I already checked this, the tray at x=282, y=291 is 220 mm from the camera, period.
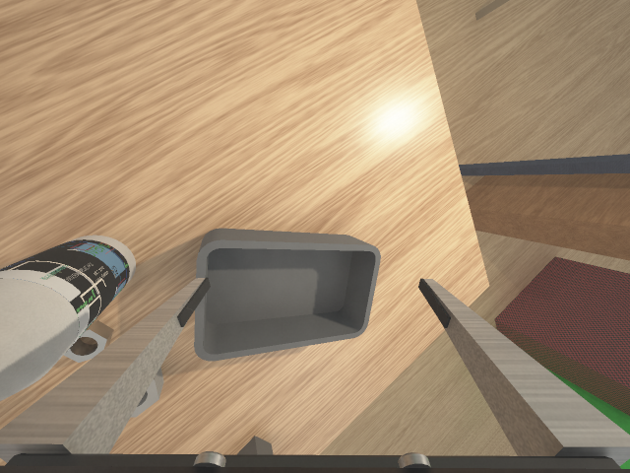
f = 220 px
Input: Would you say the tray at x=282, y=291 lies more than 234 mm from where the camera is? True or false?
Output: False
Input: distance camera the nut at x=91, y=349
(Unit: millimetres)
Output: Approximately 167 mm
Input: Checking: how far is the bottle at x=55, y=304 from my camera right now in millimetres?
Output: Approximately 92 mm
